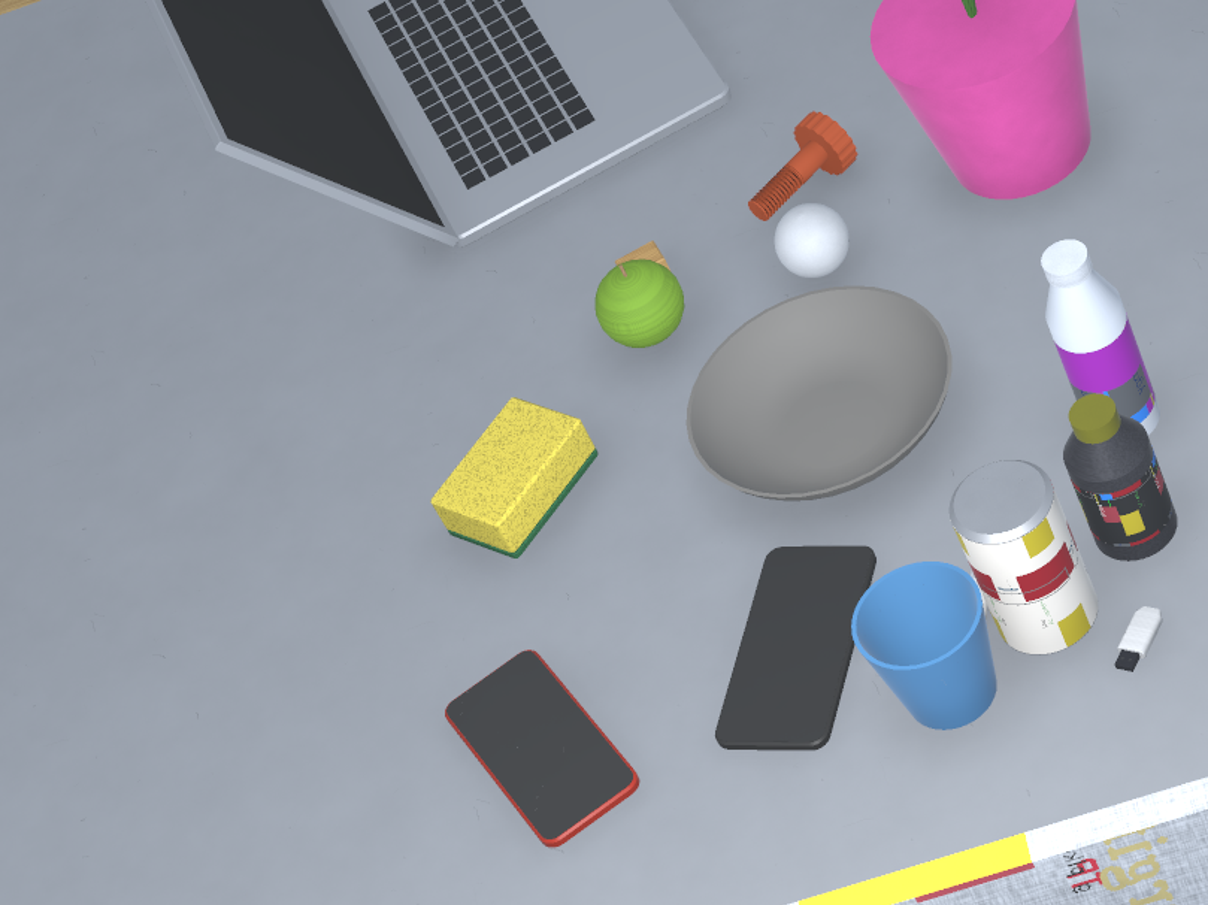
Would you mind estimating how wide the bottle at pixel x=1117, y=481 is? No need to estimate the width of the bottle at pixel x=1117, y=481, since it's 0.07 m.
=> 0.07 m
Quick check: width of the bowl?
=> 0.24 m
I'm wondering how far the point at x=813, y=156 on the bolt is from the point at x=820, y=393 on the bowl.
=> 0.27 m
